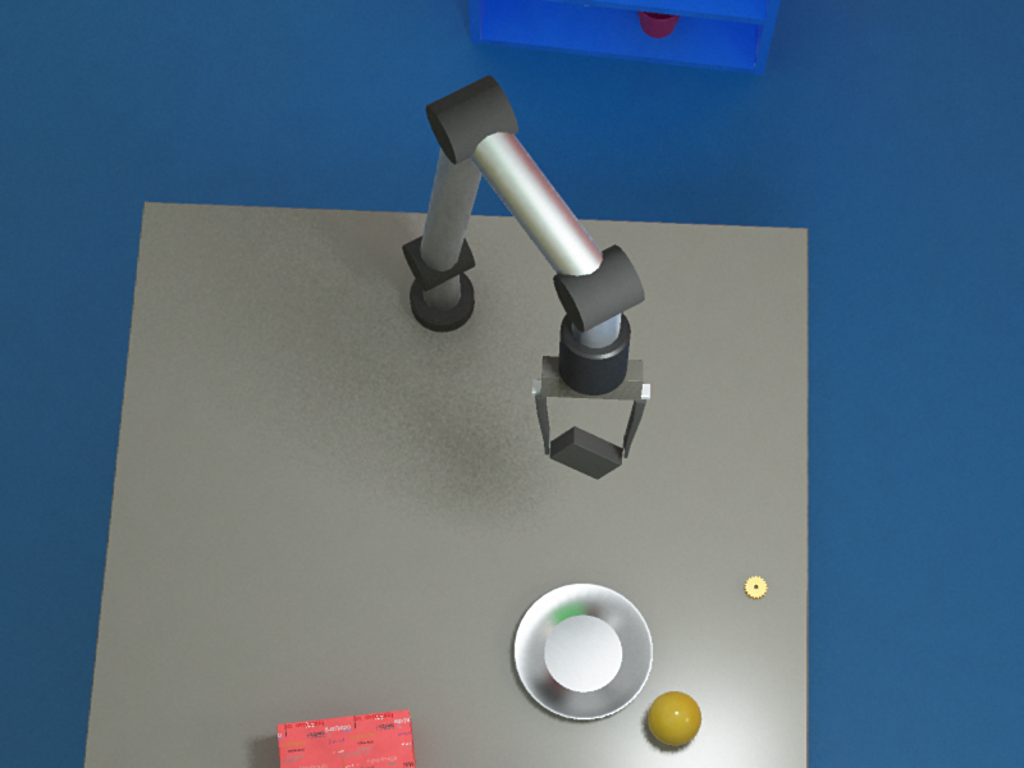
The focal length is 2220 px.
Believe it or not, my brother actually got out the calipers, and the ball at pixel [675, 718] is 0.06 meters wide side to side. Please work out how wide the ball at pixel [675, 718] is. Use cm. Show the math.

Actual span ≈ 6.0 cm (your figure)
So the width is 6.0 cm.
